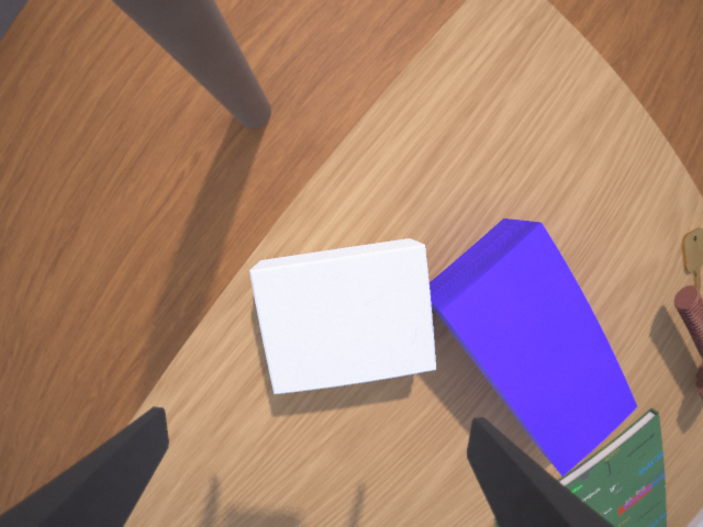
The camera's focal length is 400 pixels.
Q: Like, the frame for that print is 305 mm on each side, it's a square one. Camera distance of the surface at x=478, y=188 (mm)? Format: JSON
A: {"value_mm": 203}
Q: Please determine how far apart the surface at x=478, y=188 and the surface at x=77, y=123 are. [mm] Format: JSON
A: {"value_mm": 1171}
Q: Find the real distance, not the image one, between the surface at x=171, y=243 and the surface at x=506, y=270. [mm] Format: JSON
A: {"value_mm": 994}
